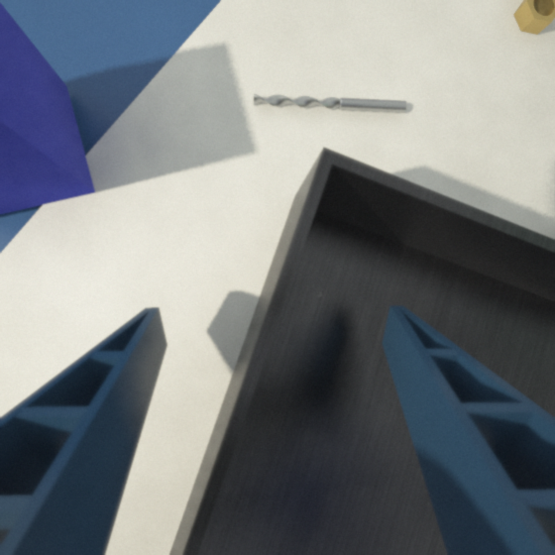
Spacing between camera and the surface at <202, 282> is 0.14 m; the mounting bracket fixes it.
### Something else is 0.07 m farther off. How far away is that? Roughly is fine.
0.21 m.

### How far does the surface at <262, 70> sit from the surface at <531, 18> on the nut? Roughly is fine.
0.12 m.

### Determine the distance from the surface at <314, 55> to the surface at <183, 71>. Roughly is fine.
0.06 m.

